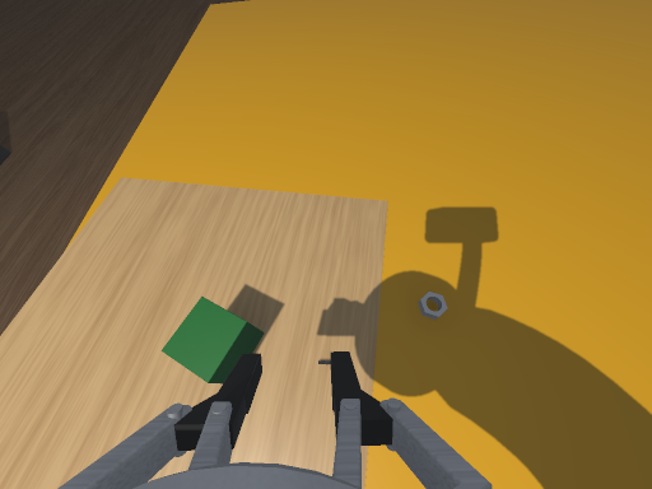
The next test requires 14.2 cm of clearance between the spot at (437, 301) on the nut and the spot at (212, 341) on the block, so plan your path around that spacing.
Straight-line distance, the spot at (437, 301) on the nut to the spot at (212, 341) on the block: 18.3 cm.
